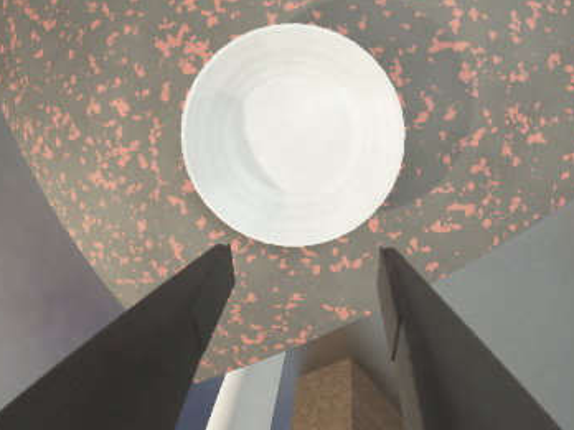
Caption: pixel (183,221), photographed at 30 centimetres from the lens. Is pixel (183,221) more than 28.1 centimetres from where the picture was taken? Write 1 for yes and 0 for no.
1
